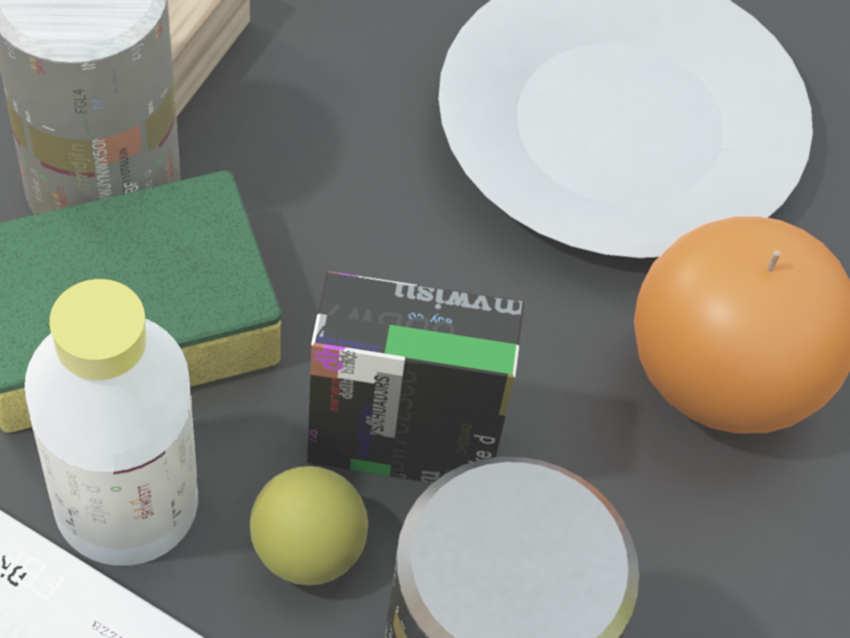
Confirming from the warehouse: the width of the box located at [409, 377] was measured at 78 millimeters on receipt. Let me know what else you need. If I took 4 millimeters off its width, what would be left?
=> It works out to 74 millimeters.
